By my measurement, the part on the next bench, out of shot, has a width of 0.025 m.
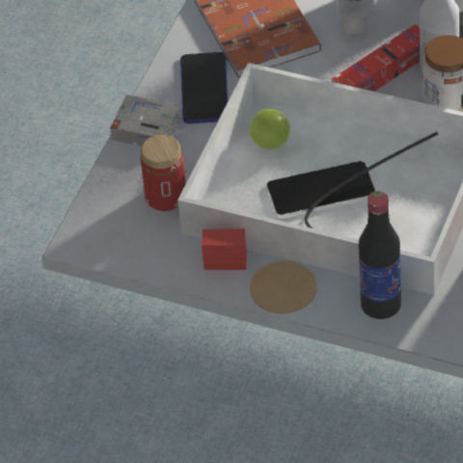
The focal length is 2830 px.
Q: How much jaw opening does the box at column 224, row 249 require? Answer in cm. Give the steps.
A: Depth ~ 418.1 cm
Edge pixels: (202, 249), (246, 249)
Span in the image = 246 - 202 = 44 px
Real span = depth * span in the image / focal length = 418.1 * 44 / 2830 = 6.5 cm
